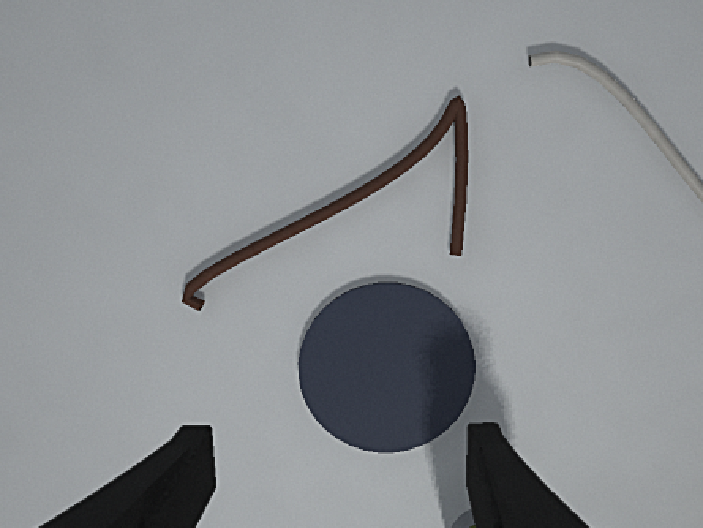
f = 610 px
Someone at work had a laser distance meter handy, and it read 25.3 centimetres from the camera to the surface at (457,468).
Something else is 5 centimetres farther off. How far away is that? 30.3 centimetres
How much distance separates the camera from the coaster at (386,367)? 24.4 centimetres
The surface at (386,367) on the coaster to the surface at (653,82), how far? 14.9 centimetres
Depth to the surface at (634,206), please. 23.2 centimetres
